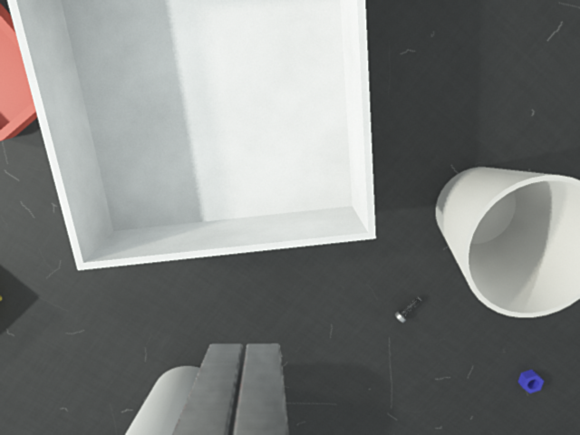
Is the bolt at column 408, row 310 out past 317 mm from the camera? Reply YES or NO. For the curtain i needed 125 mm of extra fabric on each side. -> YES
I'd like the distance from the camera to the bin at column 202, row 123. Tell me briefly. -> Looks like 331 mm.
